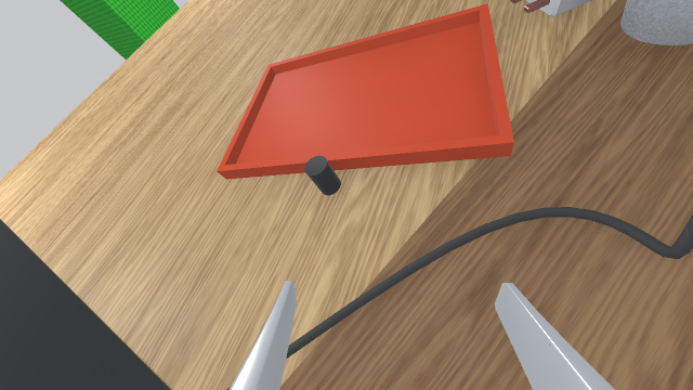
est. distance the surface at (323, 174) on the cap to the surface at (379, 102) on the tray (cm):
10.1
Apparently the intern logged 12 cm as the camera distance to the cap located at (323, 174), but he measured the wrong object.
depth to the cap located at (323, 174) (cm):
19.3
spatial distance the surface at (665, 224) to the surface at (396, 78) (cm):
20.8
